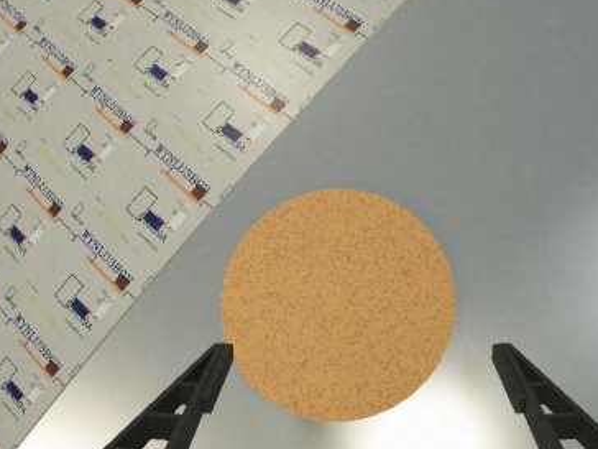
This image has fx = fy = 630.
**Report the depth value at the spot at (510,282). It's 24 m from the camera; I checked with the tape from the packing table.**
It looks closer to 23.8 centimetres, so I'd double-check that 24 m.

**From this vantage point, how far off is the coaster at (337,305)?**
About 24.4 centimetres

